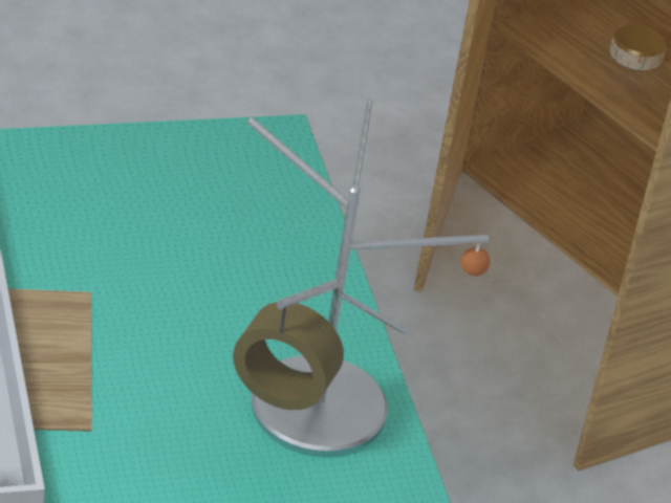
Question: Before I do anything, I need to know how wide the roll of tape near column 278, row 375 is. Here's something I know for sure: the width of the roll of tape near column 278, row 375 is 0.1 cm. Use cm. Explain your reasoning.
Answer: 0.1 cm can't be right, so I'll go by the picture.
Distance from the camera ≈ 237.2 cm
Edge pixels: (247, 326), (329, 385)
Span in pixels = √((329 − 247)² + (385 − 326)²) = 101 px
Focal length ≈ 2360 px
Real span = distance from the camera × span in pixels ÷ focal length = 237.2 × 101 ÷ 2360 = 10.2 cm
